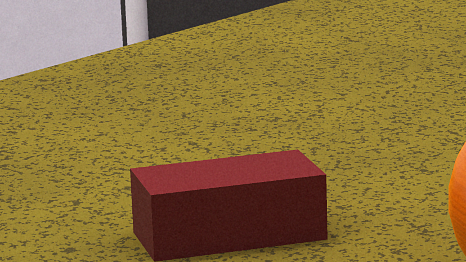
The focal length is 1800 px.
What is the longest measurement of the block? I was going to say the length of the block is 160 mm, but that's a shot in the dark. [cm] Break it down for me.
Depth ≈ 64.1 cm
Edge pixels: (132, 216), (326, 194)
Size in the image = sqrt((326 - 132)^2 + (216 - 194)^2) = 195 px
Real size = depth * size in the image / focal length = 64.1 * 195 / 1800 = 6.9 cm
